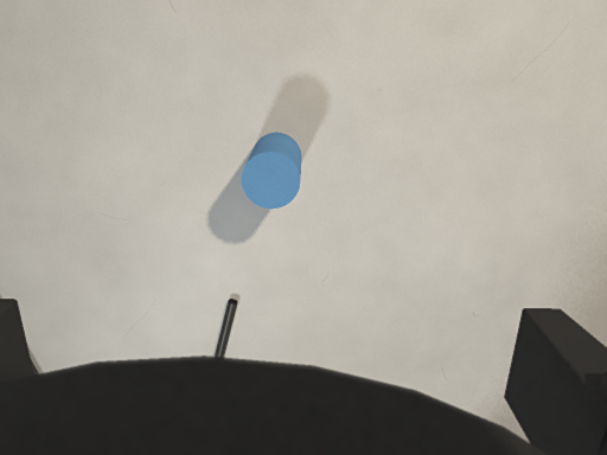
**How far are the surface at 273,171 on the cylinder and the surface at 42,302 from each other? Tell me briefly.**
Straight line: 15.7 cm.

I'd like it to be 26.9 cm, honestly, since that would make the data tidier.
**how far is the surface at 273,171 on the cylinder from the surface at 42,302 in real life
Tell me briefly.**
Estimated: 15.7 cm.

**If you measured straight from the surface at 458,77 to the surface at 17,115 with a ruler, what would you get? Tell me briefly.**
Somewhere around 19.7 cm.

